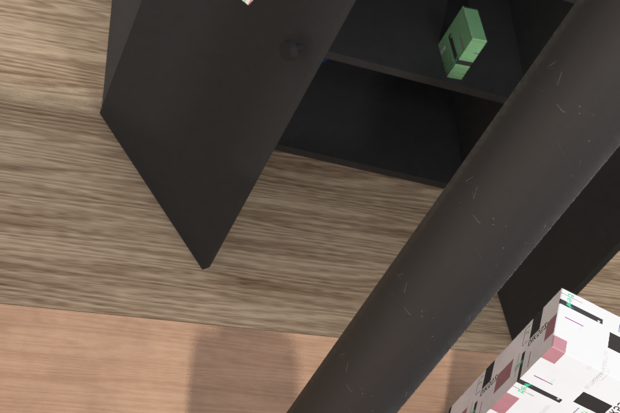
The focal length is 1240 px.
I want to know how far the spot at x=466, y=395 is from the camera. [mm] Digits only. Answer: 1129
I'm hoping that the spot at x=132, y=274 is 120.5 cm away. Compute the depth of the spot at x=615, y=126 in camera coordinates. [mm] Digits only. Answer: 567
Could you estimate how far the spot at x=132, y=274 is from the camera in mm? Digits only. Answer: 1870
